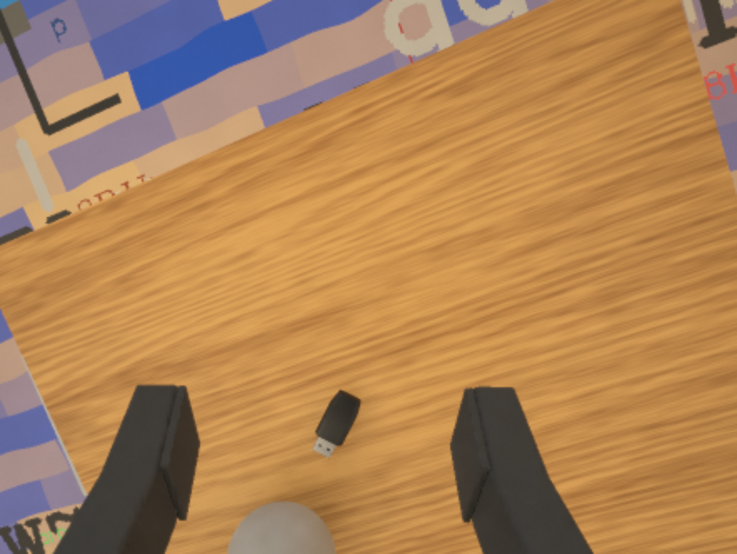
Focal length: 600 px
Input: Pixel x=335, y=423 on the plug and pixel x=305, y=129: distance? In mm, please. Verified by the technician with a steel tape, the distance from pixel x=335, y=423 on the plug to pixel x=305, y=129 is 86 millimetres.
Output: 86 millimetres.
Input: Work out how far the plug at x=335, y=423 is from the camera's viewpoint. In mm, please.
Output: Approx. 177 millimetres.
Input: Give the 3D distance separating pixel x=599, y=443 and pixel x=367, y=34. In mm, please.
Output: Approx. 131 millimetres.
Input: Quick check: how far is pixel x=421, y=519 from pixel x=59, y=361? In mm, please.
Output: Approx. 127 millimetres.
